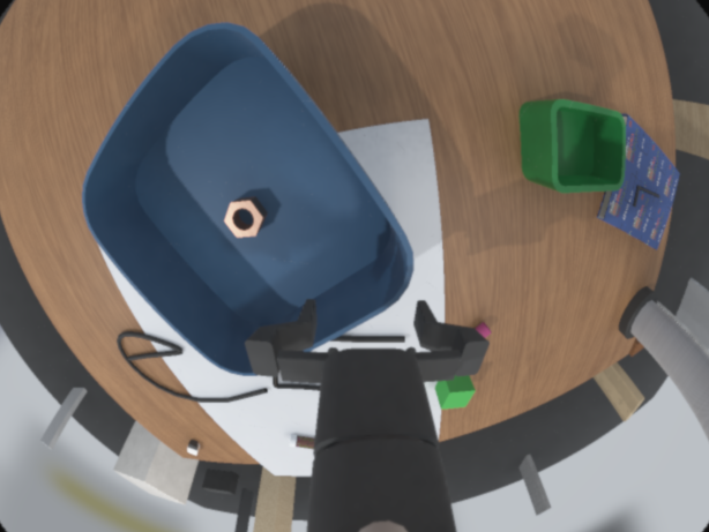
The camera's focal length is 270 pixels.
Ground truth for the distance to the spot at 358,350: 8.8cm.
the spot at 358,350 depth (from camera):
8.8cm
